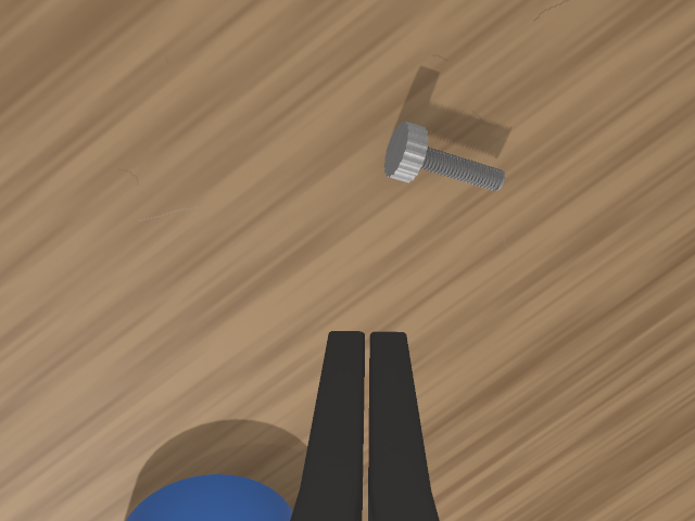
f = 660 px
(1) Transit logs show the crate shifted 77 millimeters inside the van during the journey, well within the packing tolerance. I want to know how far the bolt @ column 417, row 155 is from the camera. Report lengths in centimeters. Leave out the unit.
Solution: 15.9
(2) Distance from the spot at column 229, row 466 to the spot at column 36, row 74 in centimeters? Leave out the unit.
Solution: 12.2
